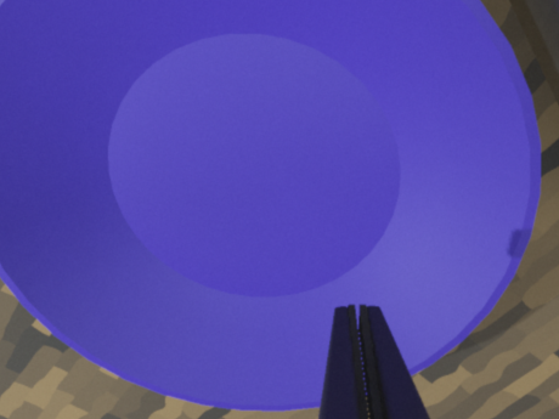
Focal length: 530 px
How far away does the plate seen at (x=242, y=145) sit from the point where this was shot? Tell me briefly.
The depth of the plate seen at (x=242, y=145) is 6.8 inches.
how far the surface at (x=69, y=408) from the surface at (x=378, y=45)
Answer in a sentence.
As the crow flies, the surface at (x=69, y=408) to the surface at (x=378, y=45) is 8.2 inches.
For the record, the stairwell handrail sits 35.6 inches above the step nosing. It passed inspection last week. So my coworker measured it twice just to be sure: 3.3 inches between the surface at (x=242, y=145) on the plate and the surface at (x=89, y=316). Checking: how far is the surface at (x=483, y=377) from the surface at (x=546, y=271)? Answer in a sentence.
The 3D distance between the surface at (x=483, y=377) and the surface at (x=546, y=271) comes to 2.3 inches.
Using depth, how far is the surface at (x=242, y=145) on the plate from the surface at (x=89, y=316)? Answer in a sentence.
Taking depth into account, the surface at (x=242, y=145) on the plate and the surface at (x=89, y=316) are 3.3 inches apart.
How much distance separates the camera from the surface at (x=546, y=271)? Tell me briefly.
The surface at (x=546, y=271) is at a depth of 7.6 inches.
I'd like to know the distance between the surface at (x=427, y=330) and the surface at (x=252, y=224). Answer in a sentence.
The 3D distance between the surface at (x=427, y=330) and the surface at (x=252, y=224) comes to 2.8 inches.
